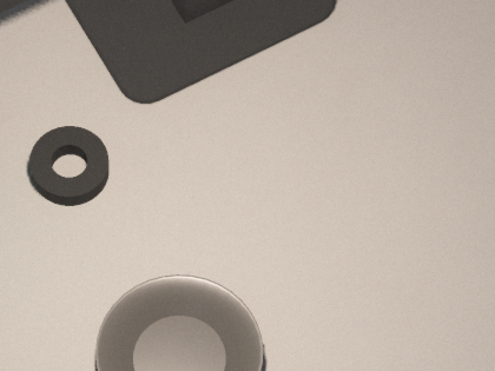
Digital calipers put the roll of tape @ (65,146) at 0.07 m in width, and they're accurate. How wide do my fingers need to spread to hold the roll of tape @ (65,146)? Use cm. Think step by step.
True span ≈ 7.0 cm (from the question)
Answer: 7.0 cm
